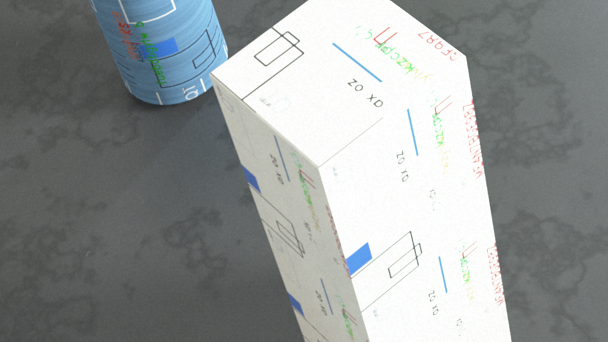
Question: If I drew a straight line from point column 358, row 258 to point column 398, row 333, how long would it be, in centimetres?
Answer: 6.7

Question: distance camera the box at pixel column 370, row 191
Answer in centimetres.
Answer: 58.8

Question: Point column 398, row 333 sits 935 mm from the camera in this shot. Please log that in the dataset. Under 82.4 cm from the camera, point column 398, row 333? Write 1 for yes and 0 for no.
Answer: 0

